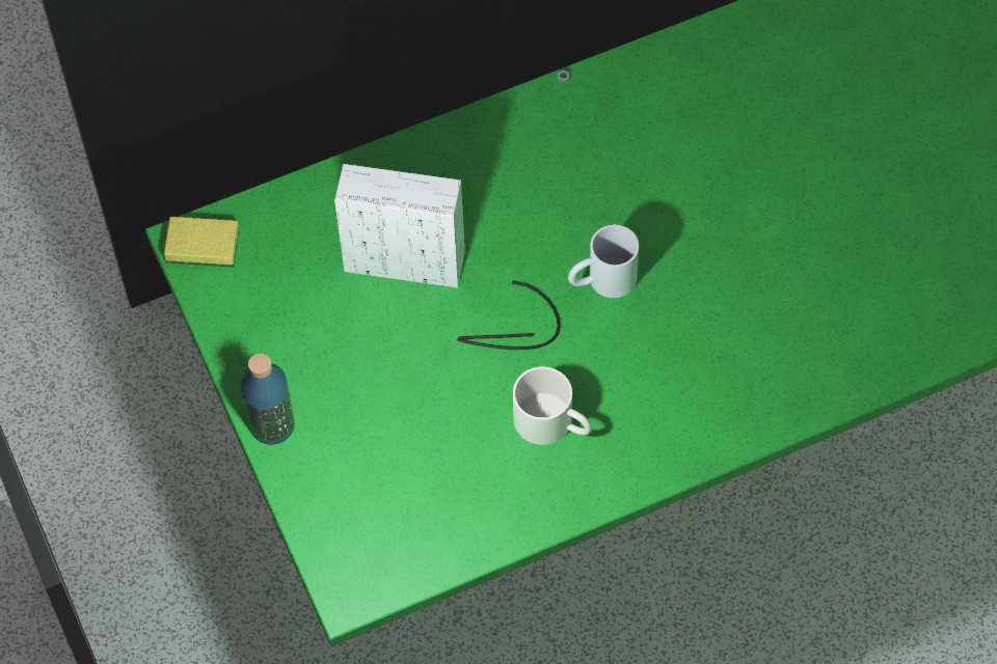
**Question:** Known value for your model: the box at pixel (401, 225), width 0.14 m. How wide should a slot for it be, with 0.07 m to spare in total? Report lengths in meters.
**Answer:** 0.21 m

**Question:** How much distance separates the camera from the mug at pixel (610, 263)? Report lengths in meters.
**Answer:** roughly 2.99 m

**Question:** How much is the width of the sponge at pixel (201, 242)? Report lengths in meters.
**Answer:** roughly 0.05 m

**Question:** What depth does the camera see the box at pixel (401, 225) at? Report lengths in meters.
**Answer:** roughly 2.88 m

